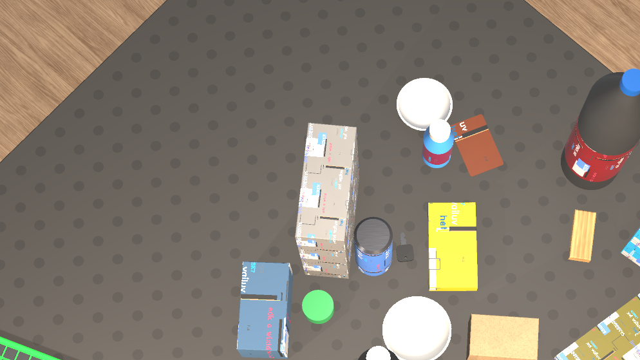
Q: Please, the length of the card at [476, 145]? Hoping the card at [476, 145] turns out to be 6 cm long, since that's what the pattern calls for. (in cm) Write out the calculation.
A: Depth ~ 175.4 cm
Endpoints: (465, 119), (487, 170)
Size in pixels = sqrt((487 - 465)**2 + (170 - 119)**2) = 56 px
Focal length ~ 1170 px
Physical size = depth * size in pixels / focal length = 175.4 * 56 / 1170 = 8.4 cm
